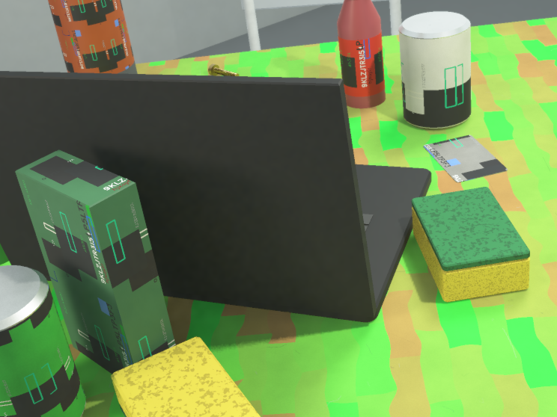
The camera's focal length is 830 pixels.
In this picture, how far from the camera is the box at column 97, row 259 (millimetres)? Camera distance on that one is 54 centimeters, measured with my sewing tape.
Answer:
540
